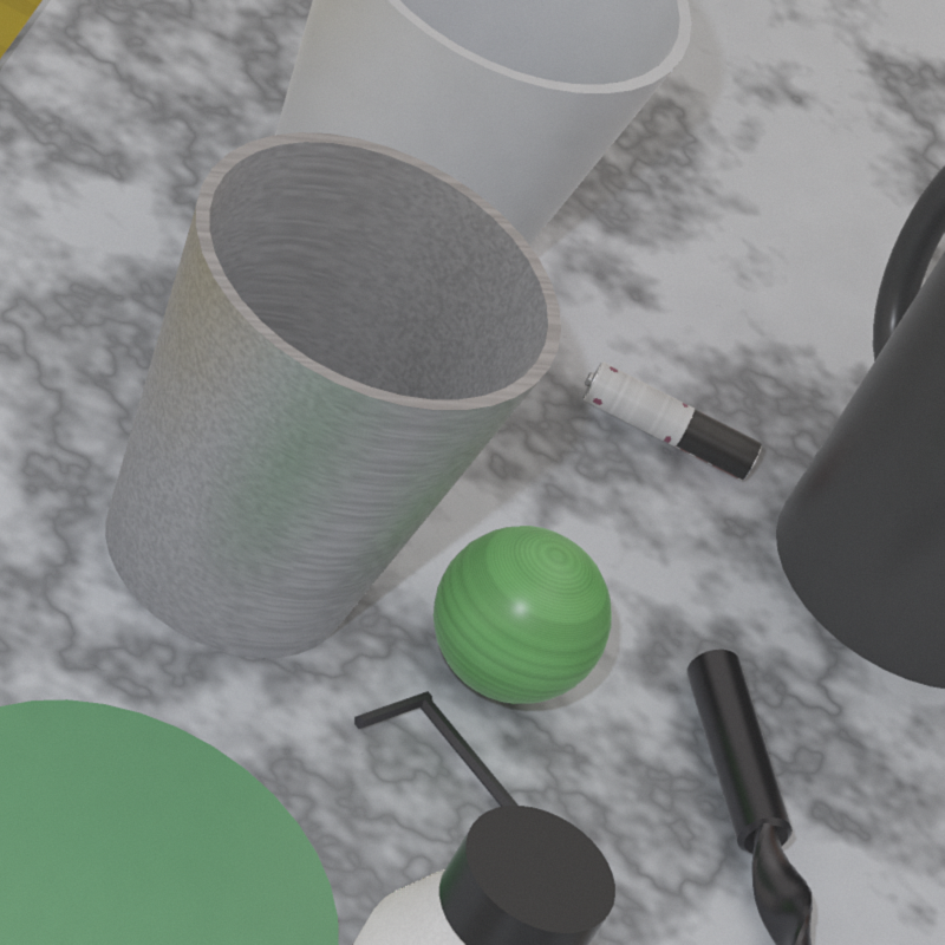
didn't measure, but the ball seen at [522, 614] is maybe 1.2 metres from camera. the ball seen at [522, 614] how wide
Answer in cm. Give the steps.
Depth ≈ 101.0 cm
Edges: (460, 552), (585, 677)
Size in the image = √((585 − 460)² + (677 − 552)²) = 177 px
Focal length ≈ 4560 px
Physical size = depth × size in the image / focal length = 101.0 × 177 / 4560 = 3.9 cm
